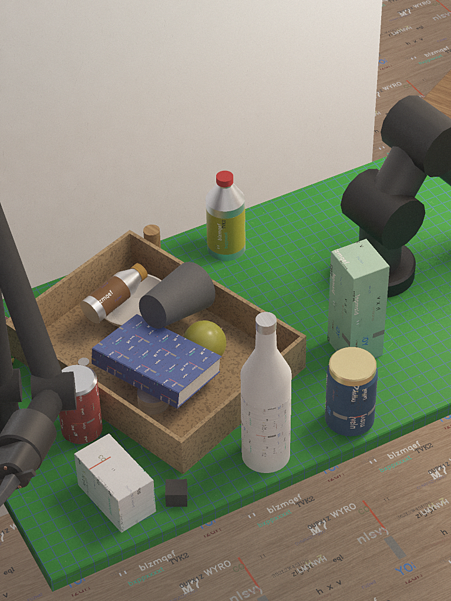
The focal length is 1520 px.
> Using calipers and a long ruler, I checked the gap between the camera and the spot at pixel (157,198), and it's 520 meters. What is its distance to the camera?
That 520 meters doesn't fit this picture. I'd estimate 3.08 meters.
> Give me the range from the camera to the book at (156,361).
2.43 meters
